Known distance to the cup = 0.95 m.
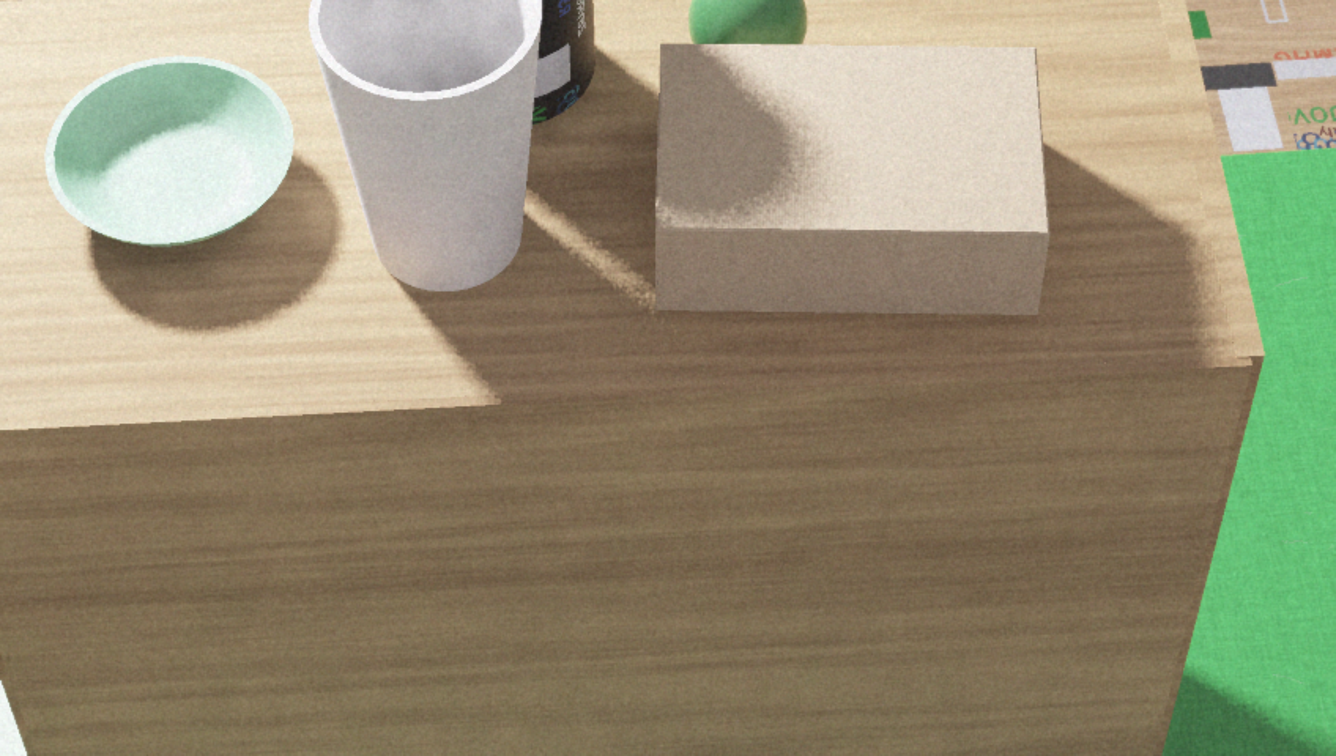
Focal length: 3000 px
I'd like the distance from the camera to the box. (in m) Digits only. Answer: 0.995
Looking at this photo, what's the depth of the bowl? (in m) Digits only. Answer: 1.057
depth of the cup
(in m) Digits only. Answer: 0.95
